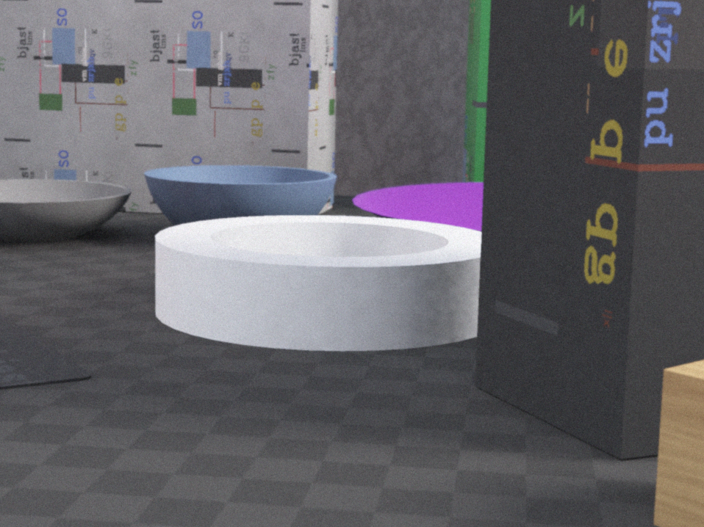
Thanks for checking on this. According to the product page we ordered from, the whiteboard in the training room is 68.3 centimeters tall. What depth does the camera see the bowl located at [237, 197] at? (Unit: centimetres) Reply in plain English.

The depth is 52.6 cm.

